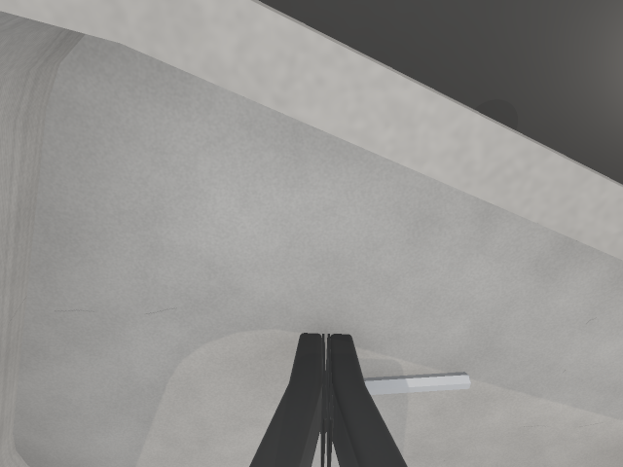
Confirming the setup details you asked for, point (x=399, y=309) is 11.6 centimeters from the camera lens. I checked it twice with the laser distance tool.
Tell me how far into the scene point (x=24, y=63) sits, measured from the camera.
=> 6.3 centimeters.
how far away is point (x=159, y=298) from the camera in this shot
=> 10.8 centimeters.
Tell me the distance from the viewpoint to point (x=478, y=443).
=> 15.6 centimeters.
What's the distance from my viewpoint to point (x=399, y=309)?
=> 11.6 centimeters.
